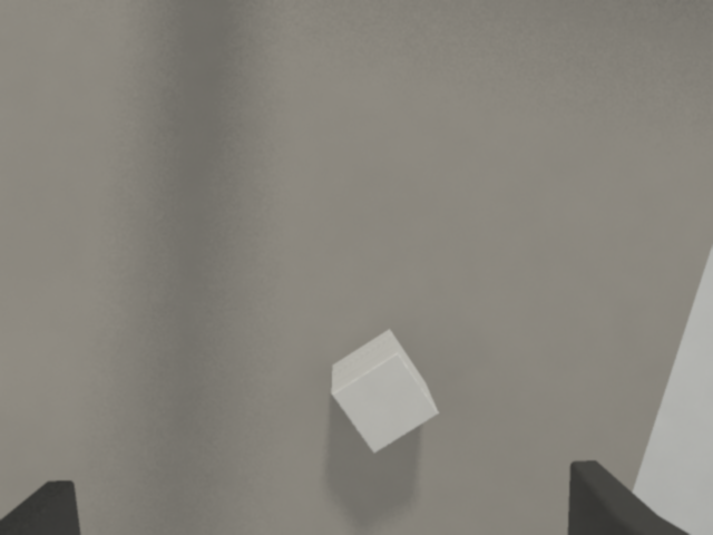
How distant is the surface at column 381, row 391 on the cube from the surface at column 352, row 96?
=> My estimate is 143 mm.
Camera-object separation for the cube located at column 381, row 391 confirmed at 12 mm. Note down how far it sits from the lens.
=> About 223 mm, going by the photo. Is 12 mm a typo?
